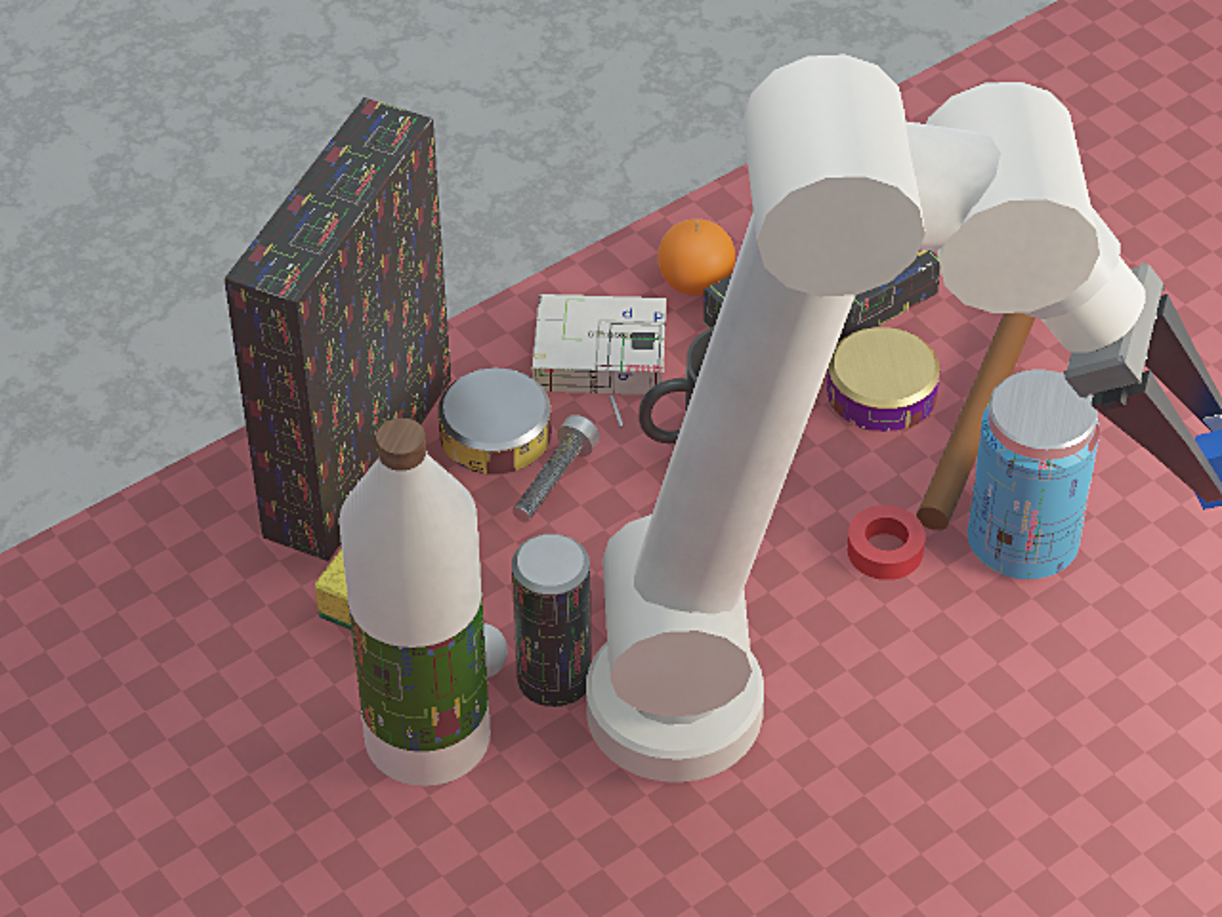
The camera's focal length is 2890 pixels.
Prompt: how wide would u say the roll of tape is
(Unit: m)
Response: 0.05

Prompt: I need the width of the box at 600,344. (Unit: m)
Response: 0.1

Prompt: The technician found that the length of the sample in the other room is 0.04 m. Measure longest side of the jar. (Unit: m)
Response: 0.16

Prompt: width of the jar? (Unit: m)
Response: 0.08

